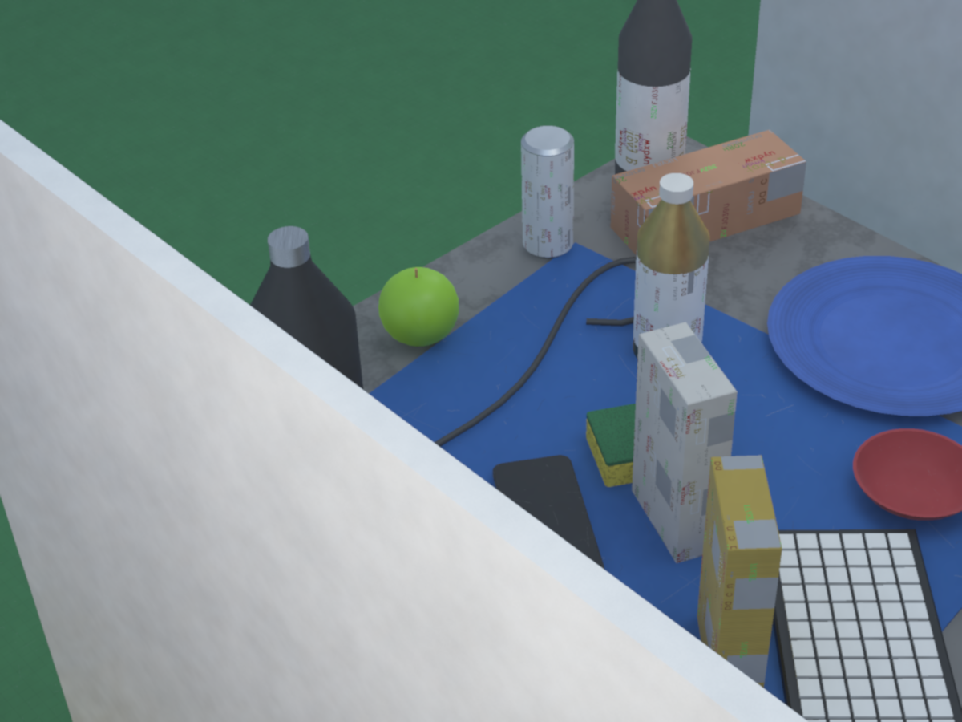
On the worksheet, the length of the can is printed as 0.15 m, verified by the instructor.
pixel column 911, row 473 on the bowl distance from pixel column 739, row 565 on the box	0.381 m
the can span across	0.056 m
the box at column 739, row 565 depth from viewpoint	1.2 m
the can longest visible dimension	0.15 m
